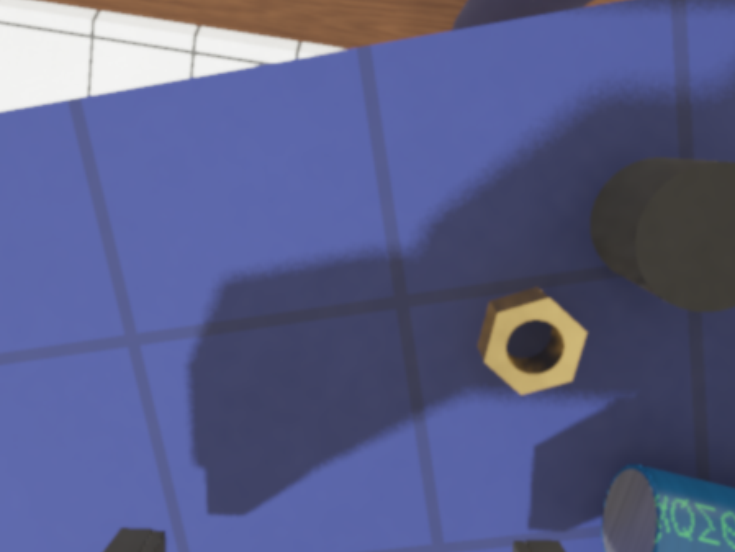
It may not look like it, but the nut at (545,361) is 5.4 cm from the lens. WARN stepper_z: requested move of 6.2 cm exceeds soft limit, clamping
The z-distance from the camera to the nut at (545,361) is 5.4 cm.
